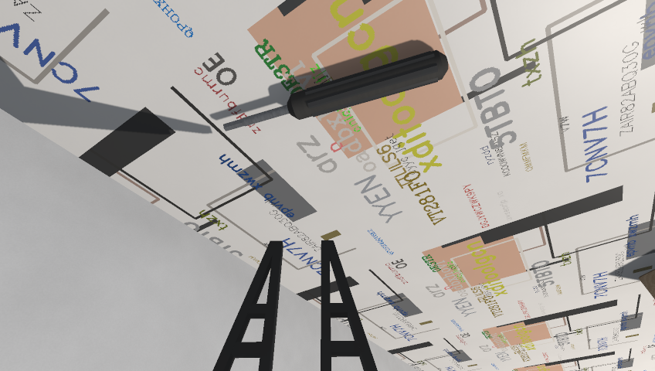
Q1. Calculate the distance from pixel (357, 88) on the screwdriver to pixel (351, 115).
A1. 2.5 centimetres.

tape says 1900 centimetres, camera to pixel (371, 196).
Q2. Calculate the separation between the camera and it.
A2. About 20.1 centimetres, going by the photo. Is 1900 centimetres a typo?

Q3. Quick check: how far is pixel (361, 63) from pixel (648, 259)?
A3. 30.3 centimetres.

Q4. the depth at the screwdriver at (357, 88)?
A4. 13.4 centimetres.

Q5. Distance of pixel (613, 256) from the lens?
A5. 26.2 centimetres.

